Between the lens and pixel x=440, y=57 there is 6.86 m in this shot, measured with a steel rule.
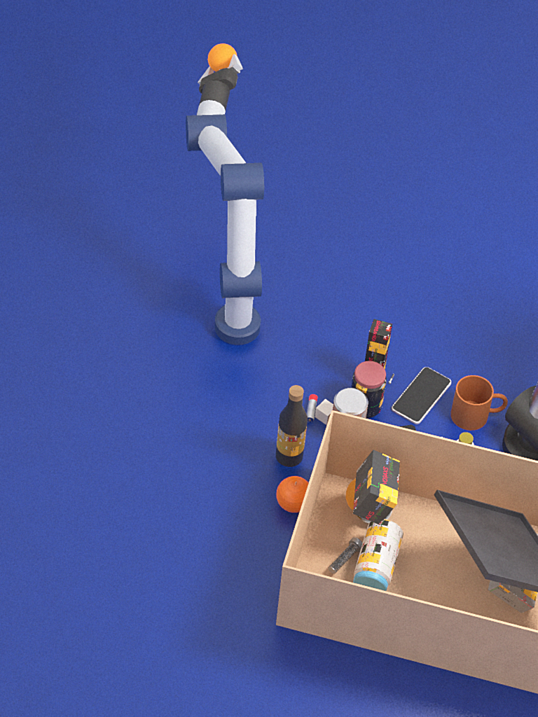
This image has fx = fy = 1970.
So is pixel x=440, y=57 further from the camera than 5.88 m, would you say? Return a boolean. true
